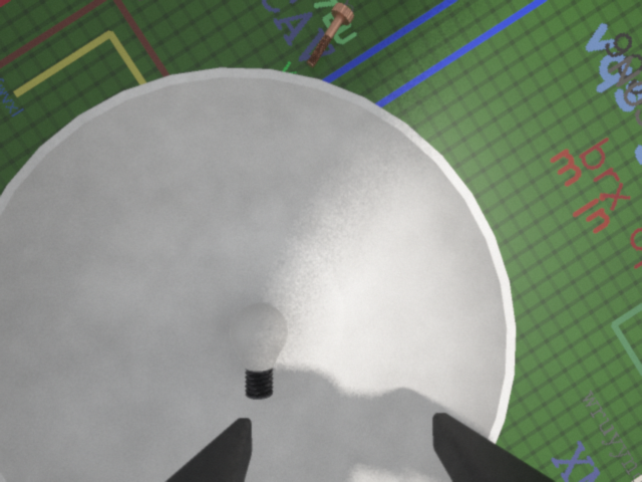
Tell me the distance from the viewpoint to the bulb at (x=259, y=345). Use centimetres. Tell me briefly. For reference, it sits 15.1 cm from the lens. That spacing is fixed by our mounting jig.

15.1 cm, going by the figure you gave.

